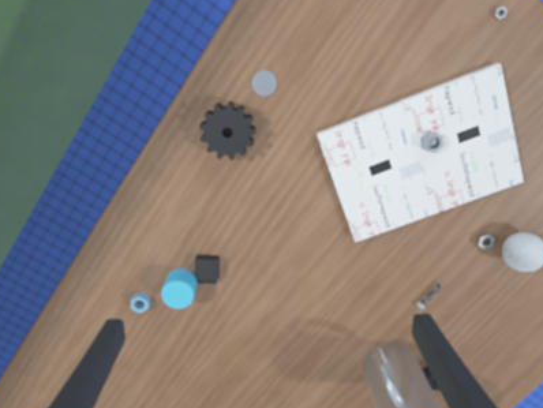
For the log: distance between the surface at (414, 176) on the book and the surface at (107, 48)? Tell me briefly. Somewhere around 36 inches.
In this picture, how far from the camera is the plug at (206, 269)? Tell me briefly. Approximately 18.5 inches.
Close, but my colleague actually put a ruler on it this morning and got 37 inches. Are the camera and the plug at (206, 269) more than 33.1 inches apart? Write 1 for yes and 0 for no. 1
